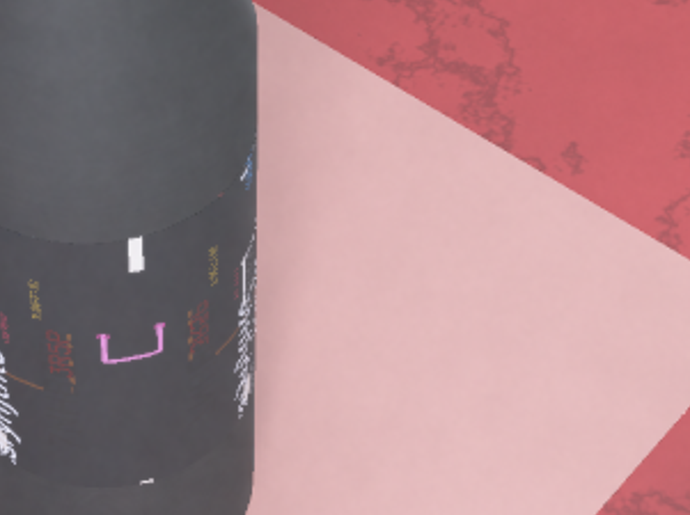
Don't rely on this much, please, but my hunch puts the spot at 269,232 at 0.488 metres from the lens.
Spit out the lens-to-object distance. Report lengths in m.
0.554 metres.
